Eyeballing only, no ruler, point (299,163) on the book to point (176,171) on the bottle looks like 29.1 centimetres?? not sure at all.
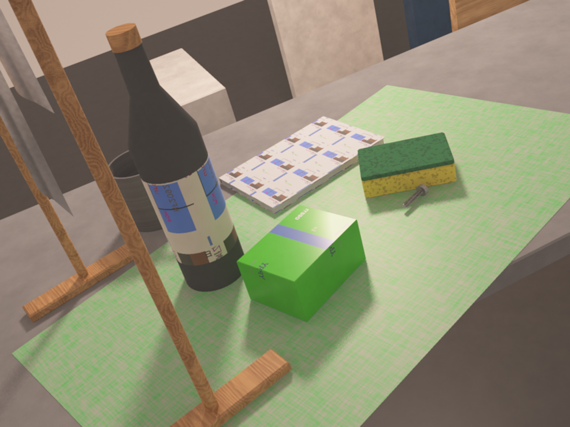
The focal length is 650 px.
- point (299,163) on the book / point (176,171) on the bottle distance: 28.9 centimetres
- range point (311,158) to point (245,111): 256.1 centimetres
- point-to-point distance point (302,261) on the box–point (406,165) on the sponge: 22.3 centimetres
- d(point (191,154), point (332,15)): 219.1 centimetres
